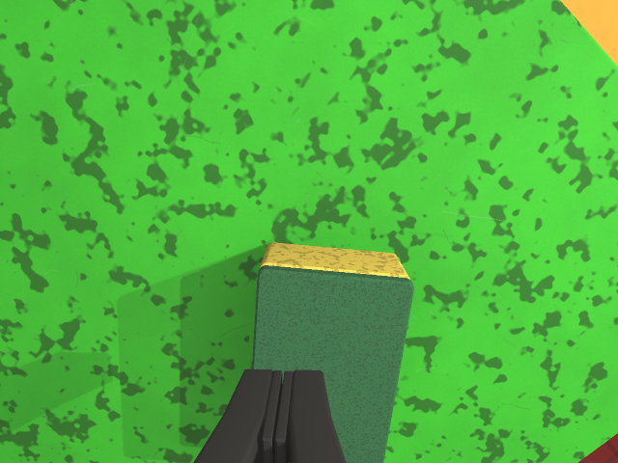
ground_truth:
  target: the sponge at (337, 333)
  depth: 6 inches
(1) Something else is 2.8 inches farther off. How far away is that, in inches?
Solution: Going by the figure you gave, it's 8.8 inches.
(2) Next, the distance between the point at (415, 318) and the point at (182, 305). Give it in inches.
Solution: It comes to 4.2 inches.
